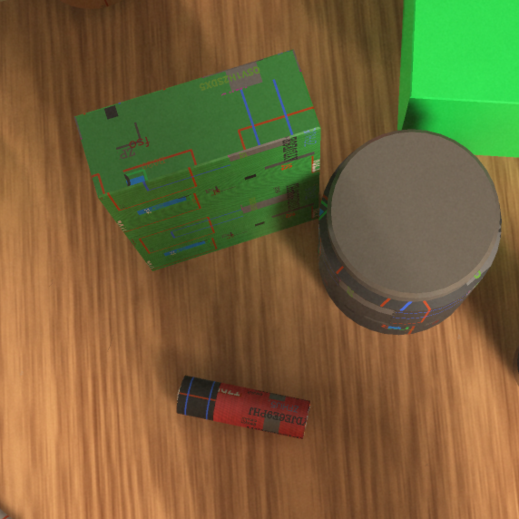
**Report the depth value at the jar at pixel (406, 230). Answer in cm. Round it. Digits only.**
56

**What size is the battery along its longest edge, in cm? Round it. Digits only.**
7

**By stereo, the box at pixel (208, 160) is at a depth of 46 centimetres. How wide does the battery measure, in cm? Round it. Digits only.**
2

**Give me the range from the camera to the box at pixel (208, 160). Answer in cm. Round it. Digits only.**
46

